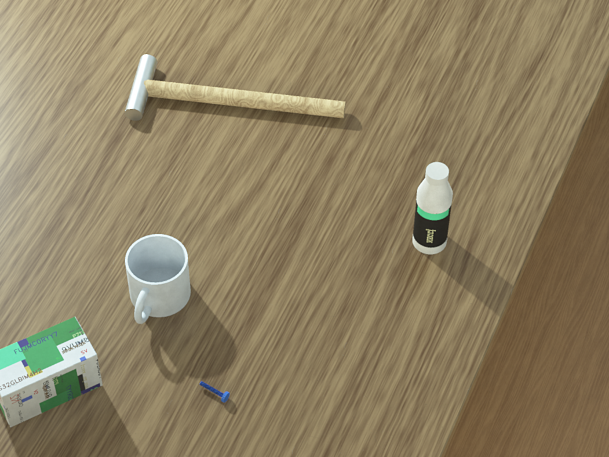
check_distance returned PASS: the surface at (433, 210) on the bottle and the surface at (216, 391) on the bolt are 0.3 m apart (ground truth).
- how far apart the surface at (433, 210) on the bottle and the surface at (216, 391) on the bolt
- 0.3 m
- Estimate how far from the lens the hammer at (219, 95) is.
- Roughly 1.85 m
